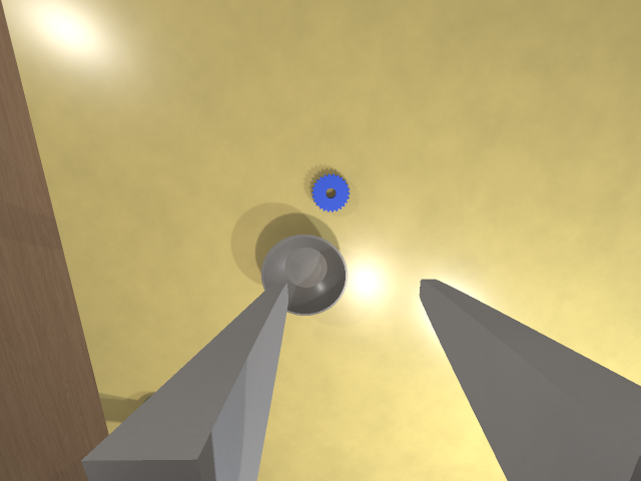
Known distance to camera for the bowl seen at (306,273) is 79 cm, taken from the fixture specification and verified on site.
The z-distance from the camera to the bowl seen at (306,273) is 79 cm.
